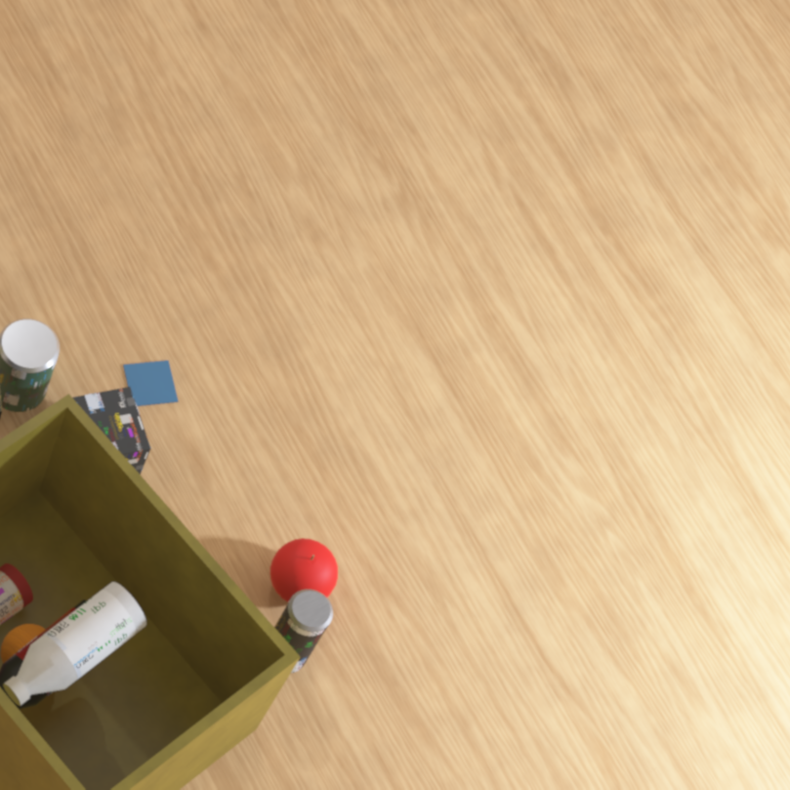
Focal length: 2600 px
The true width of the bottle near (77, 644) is 0.06 meters.
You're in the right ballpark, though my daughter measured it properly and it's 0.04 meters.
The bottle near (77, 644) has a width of 0.04 meters.
